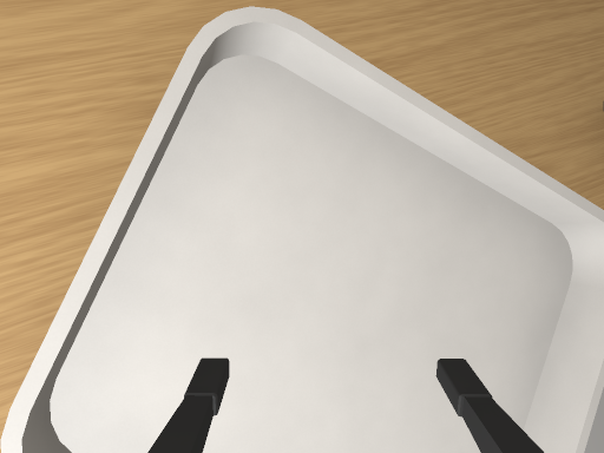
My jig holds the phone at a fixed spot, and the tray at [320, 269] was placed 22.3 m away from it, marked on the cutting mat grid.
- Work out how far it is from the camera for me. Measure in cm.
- 22.3 m can't be right. It looks like about 22.3 centimeters.
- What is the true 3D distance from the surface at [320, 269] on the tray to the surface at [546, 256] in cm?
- 16.6 centimeters
